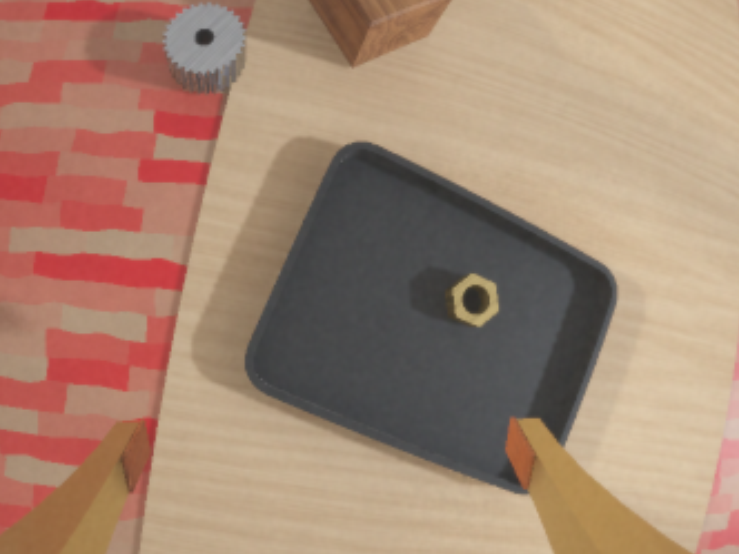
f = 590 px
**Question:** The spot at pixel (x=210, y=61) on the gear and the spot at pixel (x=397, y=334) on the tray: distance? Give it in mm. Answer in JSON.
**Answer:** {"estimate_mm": 134}

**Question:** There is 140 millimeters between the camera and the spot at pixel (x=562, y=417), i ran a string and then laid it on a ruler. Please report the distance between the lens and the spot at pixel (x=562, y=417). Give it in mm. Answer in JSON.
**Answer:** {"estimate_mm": 140}

